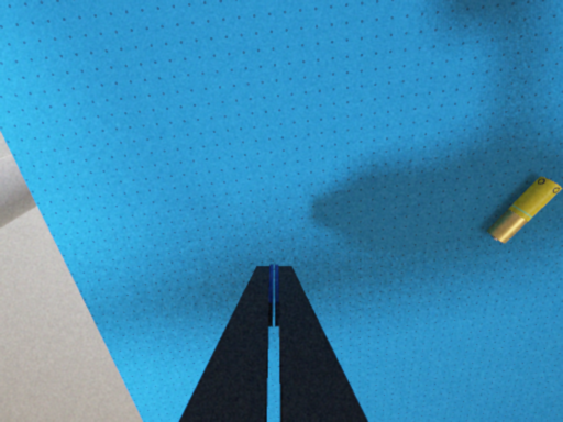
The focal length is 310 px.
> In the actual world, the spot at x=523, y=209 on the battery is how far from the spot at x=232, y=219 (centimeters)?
~20.1 cm
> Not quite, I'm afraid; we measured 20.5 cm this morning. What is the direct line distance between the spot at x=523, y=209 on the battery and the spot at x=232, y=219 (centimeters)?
20.5 cm
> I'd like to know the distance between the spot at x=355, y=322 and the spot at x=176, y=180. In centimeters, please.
~19.1 cm
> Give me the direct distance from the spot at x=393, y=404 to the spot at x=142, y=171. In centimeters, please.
~33.3 cm
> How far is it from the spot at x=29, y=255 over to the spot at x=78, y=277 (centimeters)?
~130.3 cm
